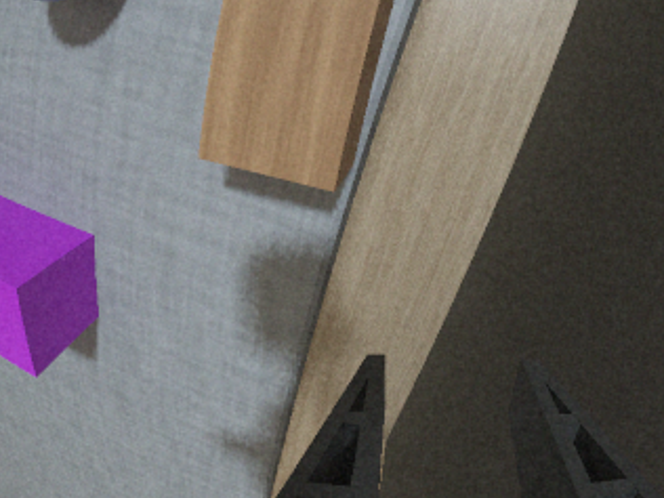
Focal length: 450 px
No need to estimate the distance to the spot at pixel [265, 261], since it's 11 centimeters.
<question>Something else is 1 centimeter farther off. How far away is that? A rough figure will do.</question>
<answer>12 centimeters</answer>
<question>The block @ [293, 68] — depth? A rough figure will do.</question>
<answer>7 centimeters</answer>
